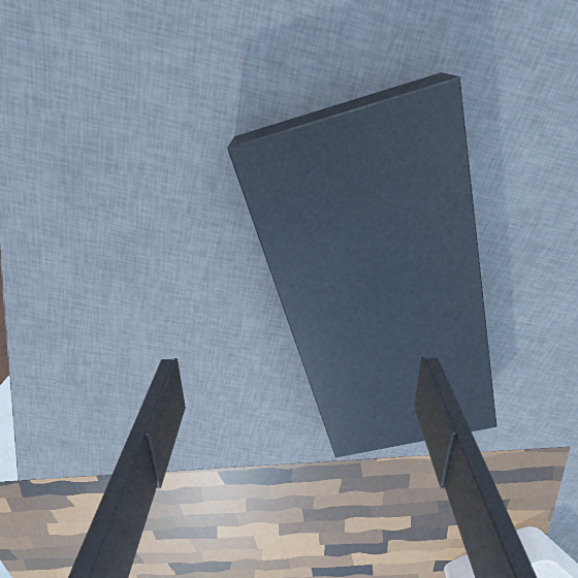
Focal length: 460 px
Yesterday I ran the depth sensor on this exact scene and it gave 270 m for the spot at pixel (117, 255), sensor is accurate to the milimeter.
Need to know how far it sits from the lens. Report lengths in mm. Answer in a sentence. I think there's been a mix-up: it looks like 266 mm, not 270 m.
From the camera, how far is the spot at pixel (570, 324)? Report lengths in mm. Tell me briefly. Depth: 284 mm.
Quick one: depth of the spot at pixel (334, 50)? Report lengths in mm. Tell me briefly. About 214 mm from the camera.
